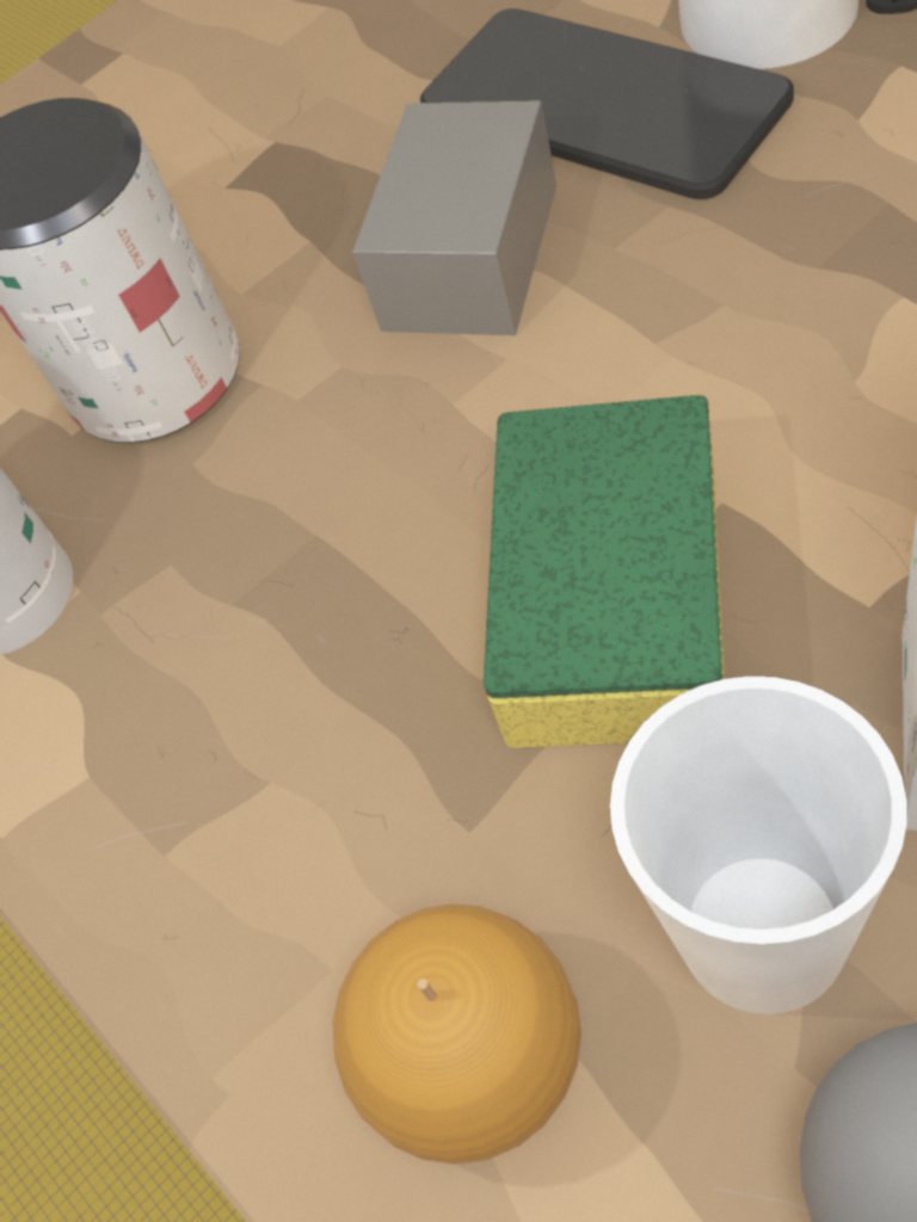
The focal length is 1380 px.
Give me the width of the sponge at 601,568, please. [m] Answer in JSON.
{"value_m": 0.069}

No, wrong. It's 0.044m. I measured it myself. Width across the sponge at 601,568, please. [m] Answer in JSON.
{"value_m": 0.044}

